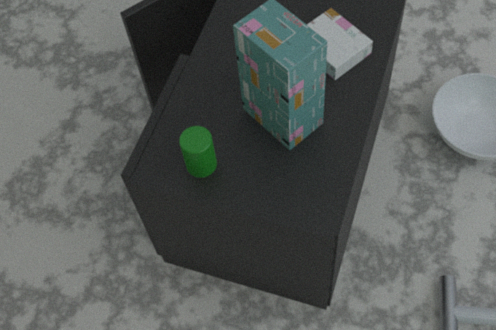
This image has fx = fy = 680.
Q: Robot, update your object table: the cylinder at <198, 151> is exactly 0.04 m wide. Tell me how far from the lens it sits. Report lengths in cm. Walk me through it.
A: Real size ≈ 4.0 cm (your figure)
Edge pixels: (183, 155), (214, 147)
Size in the image = √((214 - 183)² + (155 - 147)²) = 32 px
Depth = focal length · real size / size in the image = 680 · 4.0 / 32 = 85.0 cm
